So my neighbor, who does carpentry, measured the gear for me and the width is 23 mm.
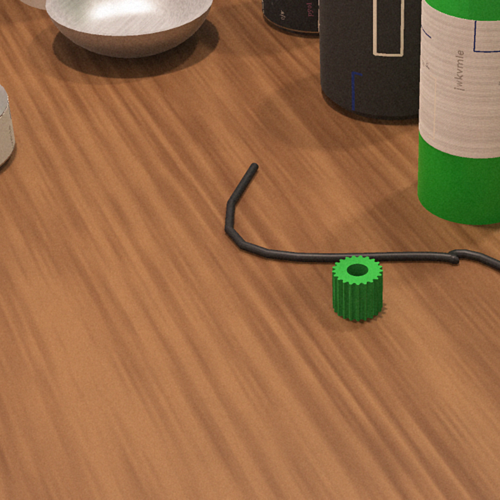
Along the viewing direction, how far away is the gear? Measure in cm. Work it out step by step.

Actual size = 2.3 cm (from the question)
Opposite edges: (332, 288), (382, 288)
Size in pixels = 382 − 332 = 50 px
Focal length ≈ 1410 px
Distance from the camera = focal length × actual size / size in pixels = 1410 × 2.3 / 50 = 64.9 cm
